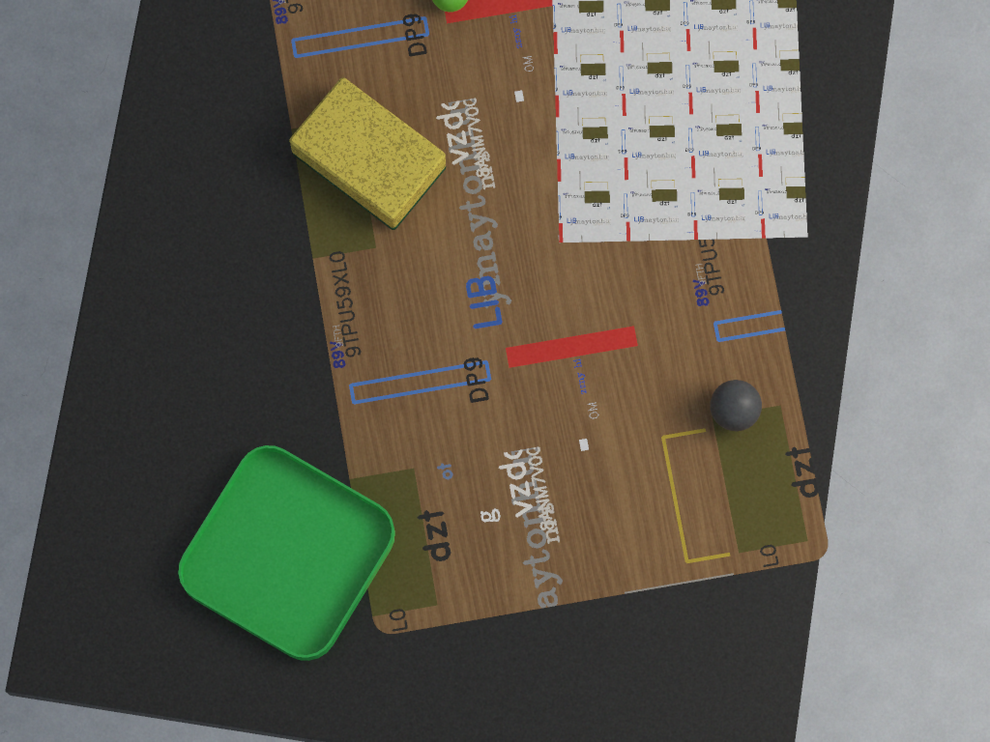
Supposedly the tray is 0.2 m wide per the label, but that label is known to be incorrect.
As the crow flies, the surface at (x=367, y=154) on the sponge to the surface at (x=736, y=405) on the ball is 0.37 m.
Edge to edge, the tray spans 0.14 m.
